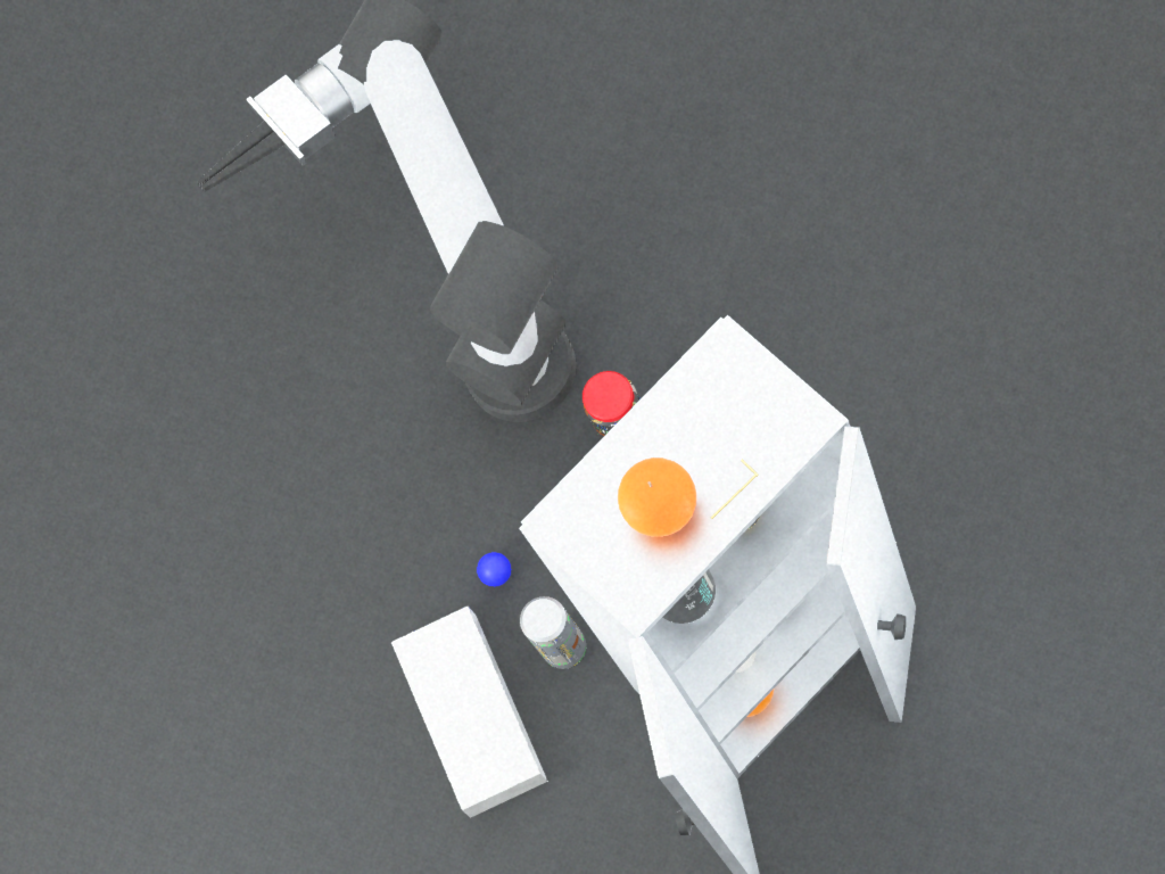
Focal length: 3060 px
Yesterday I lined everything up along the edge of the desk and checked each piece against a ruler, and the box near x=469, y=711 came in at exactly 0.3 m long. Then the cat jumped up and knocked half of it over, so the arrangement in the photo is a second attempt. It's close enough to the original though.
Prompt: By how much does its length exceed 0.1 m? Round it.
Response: 0.2 m.

